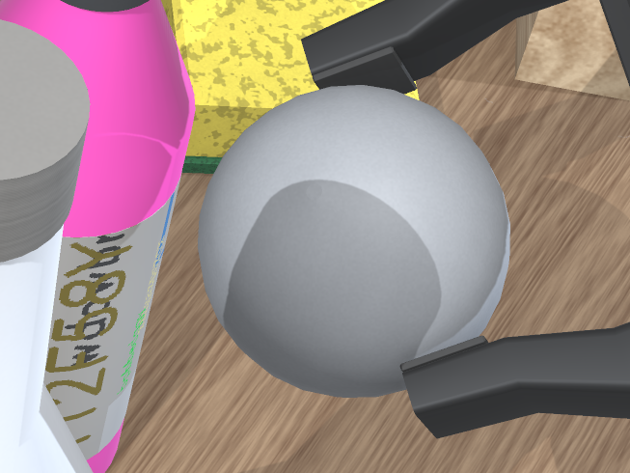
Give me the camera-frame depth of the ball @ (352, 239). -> The ball @ (352, 239) has a depth from the camera of 56.7 centimetres.
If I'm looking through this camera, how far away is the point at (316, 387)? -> In camera coordinates, the point at (316, 387) has a depth of 59 centimetres.
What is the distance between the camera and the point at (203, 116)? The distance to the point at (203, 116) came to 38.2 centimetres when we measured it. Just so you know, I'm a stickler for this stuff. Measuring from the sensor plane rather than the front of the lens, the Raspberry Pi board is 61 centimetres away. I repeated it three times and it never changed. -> The depth of the point at (203, 116) is 38.2 centimetres.
